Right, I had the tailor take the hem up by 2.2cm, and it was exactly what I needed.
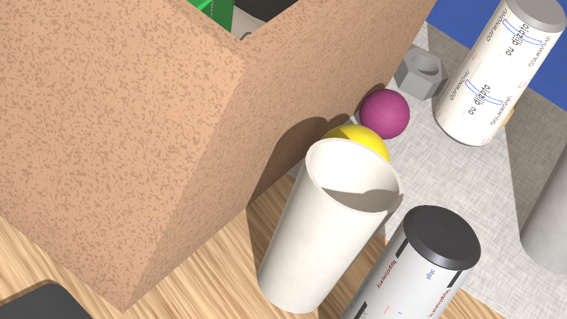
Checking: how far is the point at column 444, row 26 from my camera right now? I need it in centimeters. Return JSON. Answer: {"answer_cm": 262.5}
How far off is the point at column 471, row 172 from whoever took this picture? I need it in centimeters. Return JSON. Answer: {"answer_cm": 124.8}
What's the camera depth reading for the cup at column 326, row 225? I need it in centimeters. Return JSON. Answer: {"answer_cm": 99.6}
